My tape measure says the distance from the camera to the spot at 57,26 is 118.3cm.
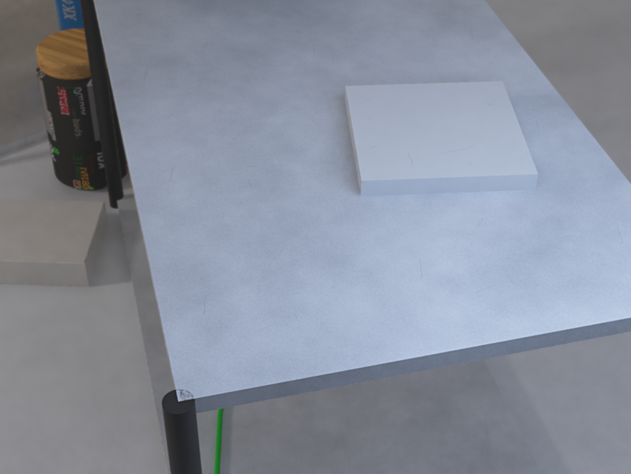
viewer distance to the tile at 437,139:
55.3cm.
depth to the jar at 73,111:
91.2cm.
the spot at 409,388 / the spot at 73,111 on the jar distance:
36.8cm.
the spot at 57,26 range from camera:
118.3cm.
